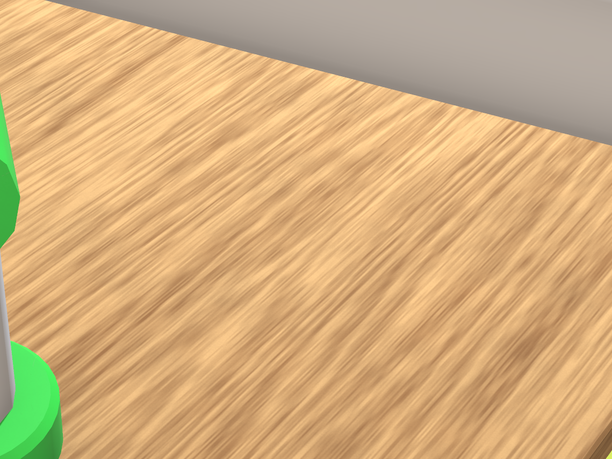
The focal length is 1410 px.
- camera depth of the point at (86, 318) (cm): 77
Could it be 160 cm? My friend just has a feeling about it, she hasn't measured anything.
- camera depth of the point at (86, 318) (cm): 77
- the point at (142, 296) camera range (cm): 78
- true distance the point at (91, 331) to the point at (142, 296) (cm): 4
